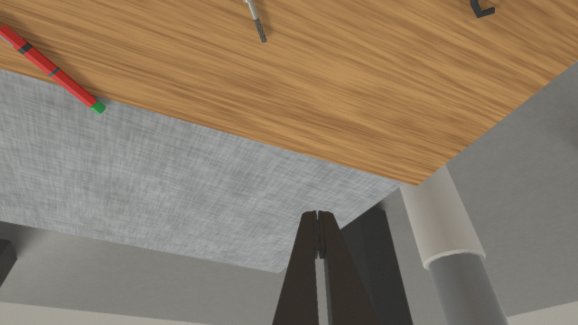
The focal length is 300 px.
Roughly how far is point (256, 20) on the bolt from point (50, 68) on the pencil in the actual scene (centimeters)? 15.4
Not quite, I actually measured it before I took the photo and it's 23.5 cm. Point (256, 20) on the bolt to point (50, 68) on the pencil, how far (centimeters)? 23.5
